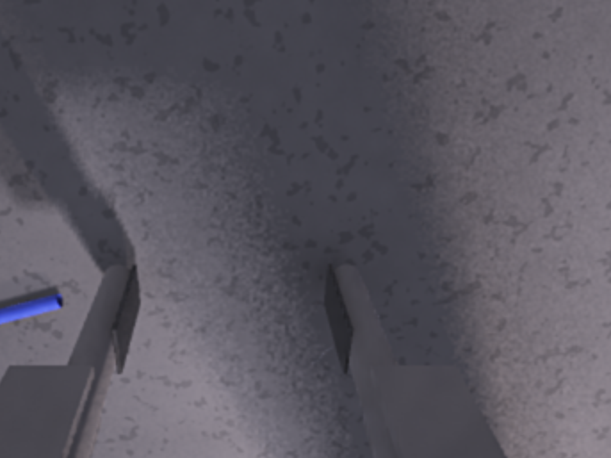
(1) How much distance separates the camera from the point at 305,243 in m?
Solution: 0.167 meters
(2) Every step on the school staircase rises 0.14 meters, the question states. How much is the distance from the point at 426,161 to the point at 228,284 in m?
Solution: 0.072 meters
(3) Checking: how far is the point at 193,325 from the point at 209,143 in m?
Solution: 0.065 meters
